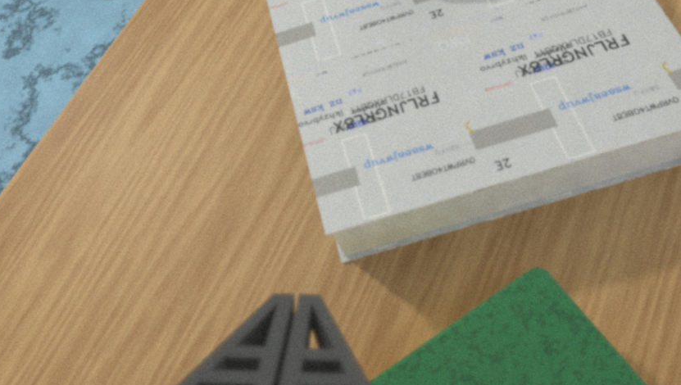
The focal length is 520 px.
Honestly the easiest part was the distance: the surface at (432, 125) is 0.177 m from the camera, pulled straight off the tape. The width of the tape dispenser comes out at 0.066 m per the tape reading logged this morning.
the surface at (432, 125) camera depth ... 0.177 m
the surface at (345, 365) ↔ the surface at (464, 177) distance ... 0.095 m
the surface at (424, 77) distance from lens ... 0.185 m
